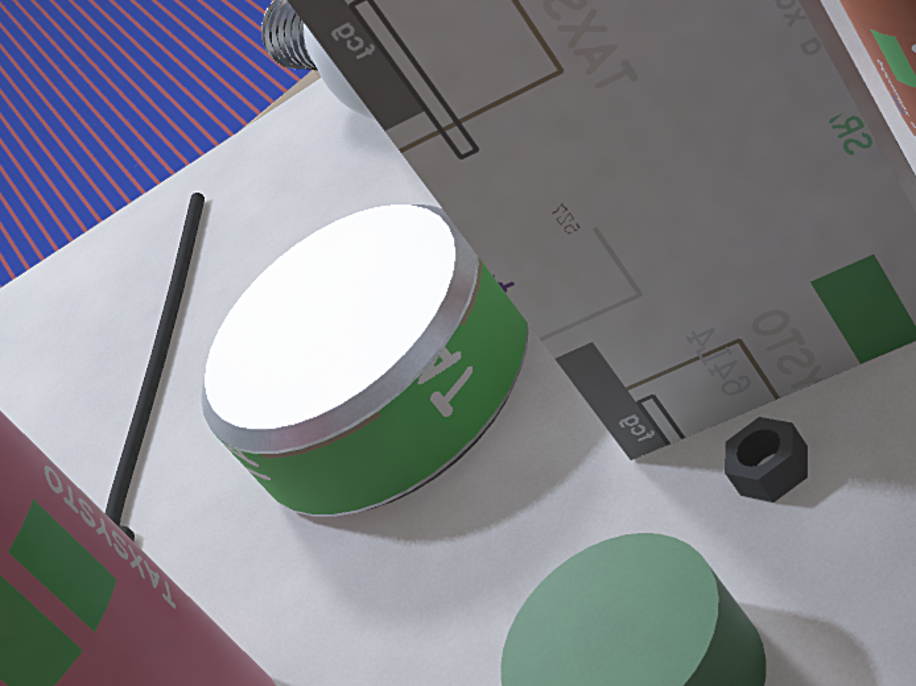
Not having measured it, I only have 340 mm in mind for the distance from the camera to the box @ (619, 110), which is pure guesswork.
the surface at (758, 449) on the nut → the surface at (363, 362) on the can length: 103 mm.
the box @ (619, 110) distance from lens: 390 mm.
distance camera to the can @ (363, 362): 475 mm.
